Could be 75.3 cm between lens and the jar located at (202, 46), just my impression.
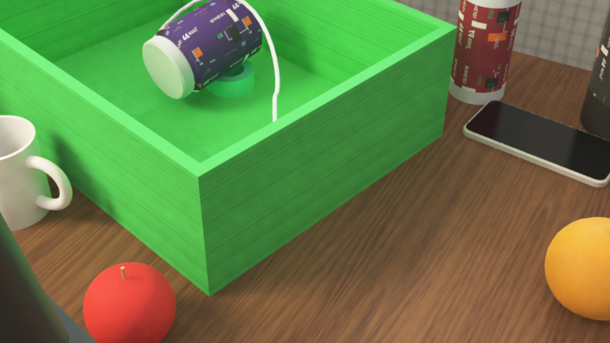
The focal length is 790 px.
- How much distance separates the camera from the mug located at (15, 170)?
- 63.8 cm
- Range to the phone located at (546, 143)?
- 76.1 cm
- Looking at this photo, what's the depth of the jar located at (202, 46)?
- 76.3 cm
